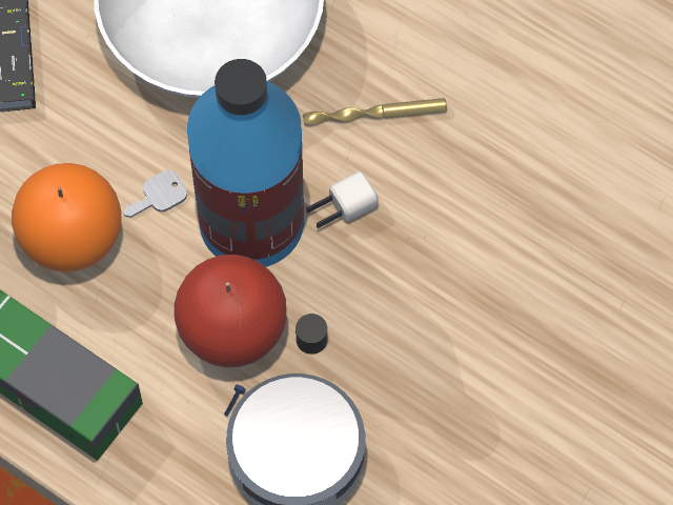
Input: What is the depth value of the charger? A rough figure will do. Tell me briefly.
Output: 1.4 m from the camera.
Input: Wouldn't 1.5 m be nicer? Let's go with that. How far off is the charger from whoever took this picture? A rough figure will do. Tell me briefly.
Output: Approximately 1.4 m.
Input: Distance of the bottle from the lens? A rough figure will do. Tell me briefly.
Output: 1.3 m, roughly.
